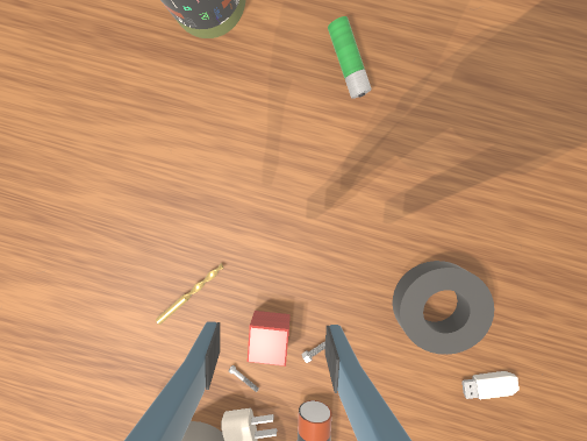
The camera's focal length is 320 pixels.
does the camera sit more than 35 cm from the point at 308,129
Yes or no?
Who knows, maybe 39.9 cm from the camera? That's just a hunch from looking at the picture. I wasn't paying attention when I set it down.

no

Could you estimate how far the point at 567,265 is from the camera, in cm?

24.9 cm

